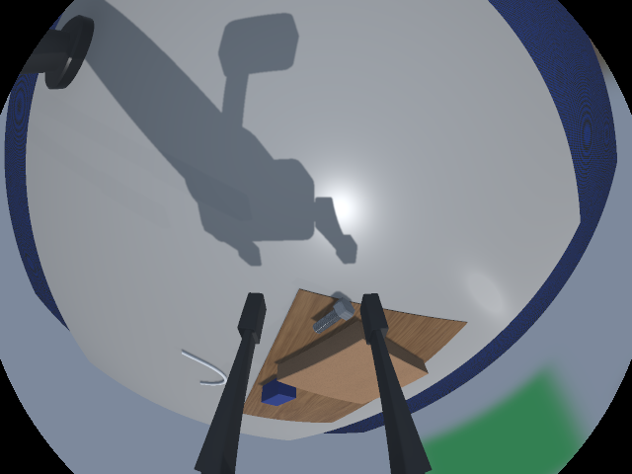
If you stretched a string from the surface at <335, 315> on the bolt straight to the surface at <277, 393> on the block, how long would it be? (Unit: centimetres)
17.6 cm.
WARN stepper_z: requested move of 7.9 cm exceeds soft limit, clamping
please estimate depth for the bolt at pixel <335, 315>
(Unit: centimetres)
18.6 cm.
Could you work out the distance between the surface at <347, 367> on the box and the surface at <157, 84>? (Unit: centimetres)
33.5 cm.
